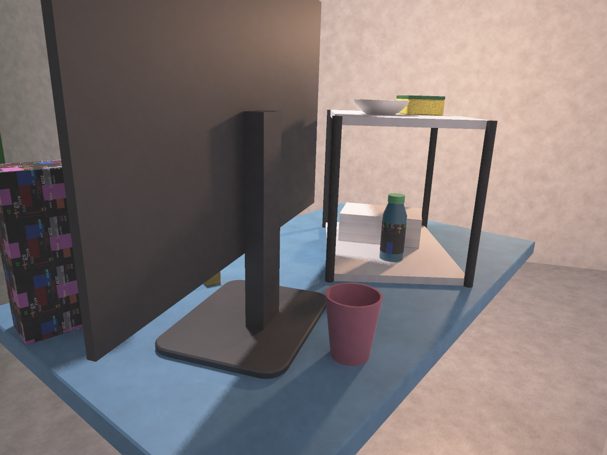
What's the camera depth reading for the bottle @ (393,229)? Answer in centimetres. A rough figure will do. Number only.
78
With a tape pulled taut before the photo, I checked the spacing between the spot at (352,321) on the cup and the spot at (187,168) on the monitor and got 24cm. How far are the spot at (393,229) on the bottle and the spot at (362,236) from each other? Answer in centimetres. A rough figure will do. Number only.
12
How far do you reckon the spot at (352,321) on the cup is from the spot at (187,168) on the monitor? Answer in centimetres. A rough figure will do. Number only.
24
